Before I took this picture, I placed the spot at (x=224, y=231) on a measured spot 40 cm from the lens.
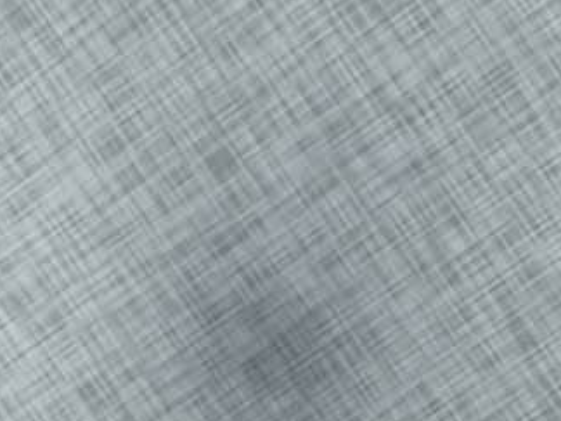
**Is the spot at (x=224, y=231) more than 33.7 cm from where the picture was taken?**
yep

